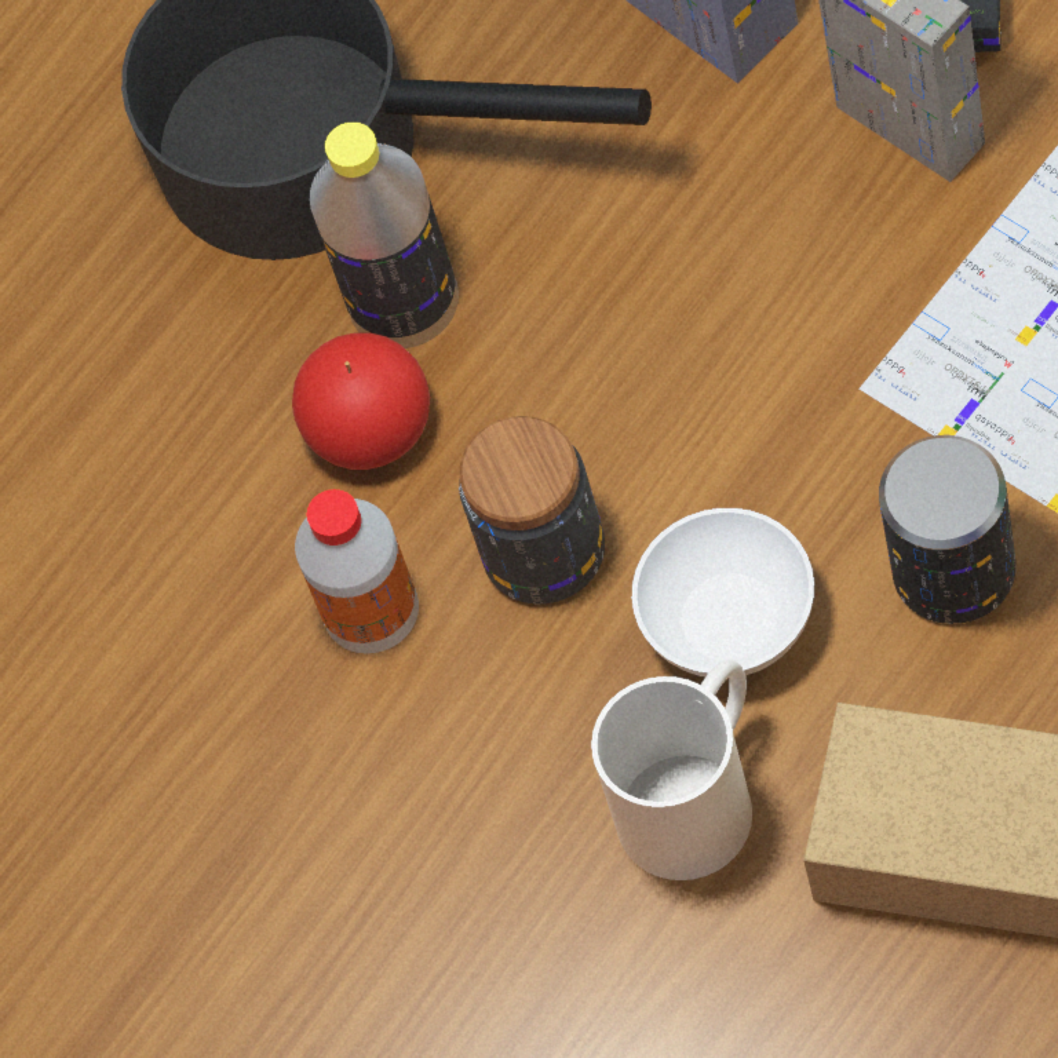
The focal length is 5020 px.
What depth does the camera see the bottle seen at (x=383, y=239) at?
298 cm.

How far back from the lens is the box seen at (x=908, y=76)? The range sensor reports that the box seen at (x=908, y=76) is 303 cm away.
303 cm.

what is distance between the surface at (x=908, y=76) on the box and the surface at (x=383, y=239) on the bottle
33 cm.

